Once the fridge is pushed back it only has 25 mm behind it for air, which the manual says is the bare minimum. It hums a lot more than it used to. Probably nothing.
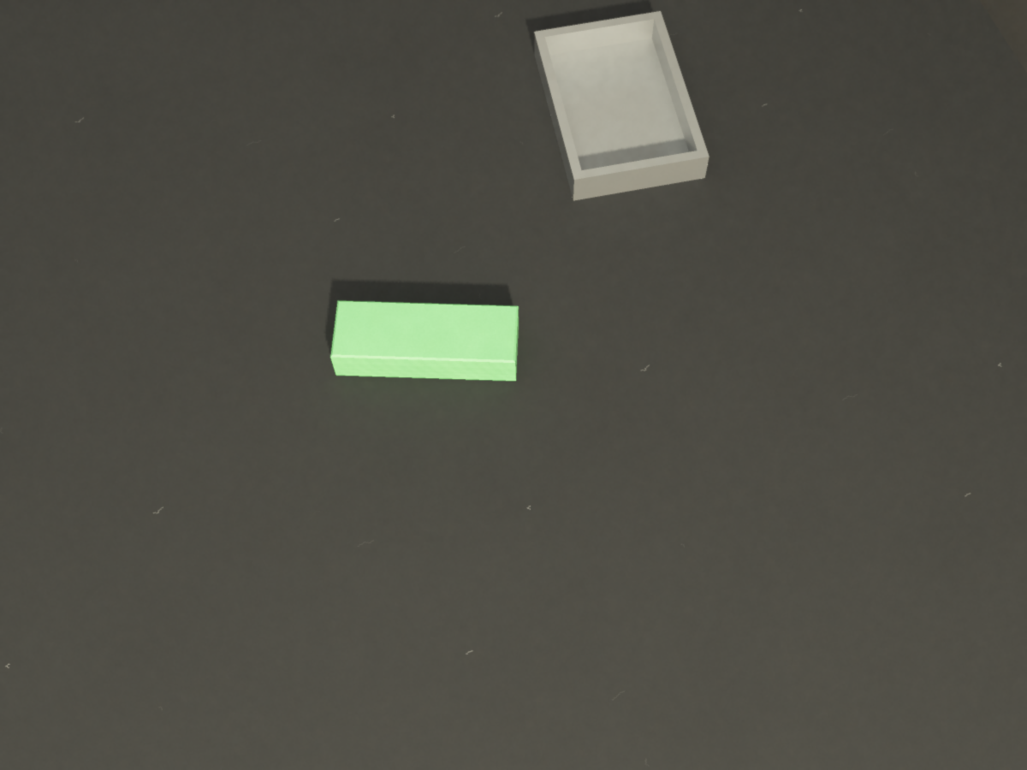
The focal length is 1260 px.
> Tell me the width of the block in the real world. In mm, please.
33 mm
